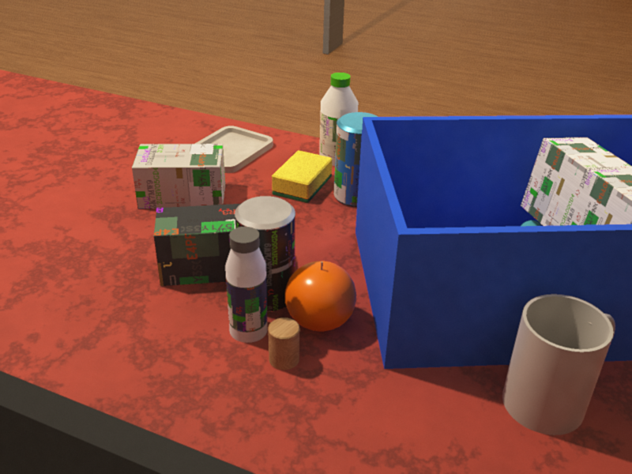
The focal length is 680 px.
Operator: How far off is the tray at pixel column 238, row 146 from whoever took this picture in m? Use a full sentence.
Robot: Measured from the camera, the tray at pixel column 238, row 146 is 1.131 m away.
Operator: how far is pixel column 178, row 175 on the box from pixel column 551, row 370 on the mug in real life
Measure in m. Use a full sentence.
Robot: In the real scene, pixel column 551, row 370 on the mug and pixel column 178, row 175 on the box are separated by 0.56 m, point to point.
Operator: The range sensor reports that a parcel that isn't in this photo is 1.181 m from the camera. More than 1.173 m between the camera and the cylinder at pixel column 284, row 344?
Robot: no
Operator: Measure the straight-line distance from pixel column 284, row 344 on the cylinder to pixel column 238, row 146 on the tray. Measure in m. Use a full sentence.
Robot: As the crow flies, pixel column 284, row 344 on the cylinder to pixel column 238, row 146 on the tray is 0.522 m.
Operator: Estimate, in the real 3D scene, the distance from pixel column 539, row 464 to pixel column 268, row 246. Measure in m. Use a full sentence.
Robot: A string stretched from pixel column 539, row 464 to pixel column 268, row 246 would measure 0.34 m.
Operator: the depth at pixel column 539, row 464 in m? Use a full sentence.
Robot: Measured from the camera, pixel column 539, row 464 is 0.618 m away.
